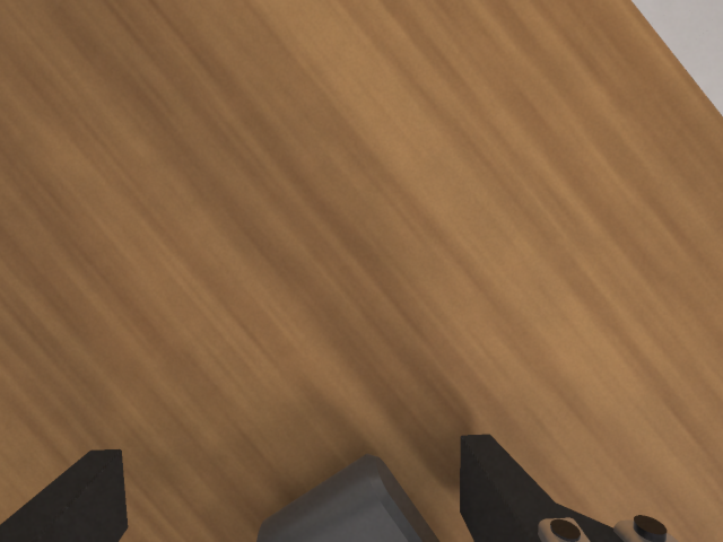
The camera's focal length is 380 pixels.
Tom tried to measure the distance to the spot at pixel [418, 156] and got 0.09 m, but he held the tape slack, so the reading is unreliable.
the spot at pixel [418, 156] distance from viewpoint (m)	0.1
